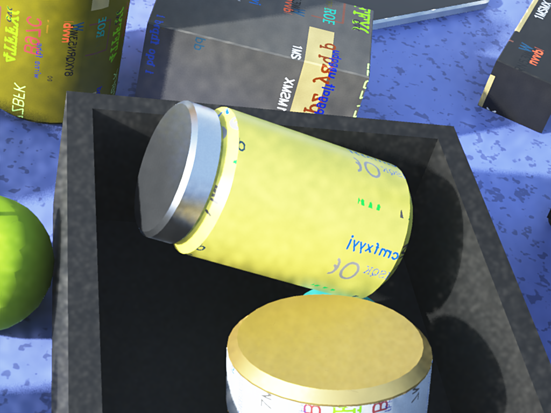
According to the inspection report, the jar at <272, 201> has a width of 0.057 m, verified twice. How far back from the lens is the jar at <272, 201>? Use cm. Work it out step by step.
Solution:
Physical size = 5.7 cm (given)
Opposite edges: (251, 272), (298, 132)
Size in pixels = √((298 - 251)² + (272 - 132)²) = 148 px
Focal length ≈ 1100 px
Distance = focal length · physical size / size in pixels = 1100 · 5.7 / 148 = 42.4 cm
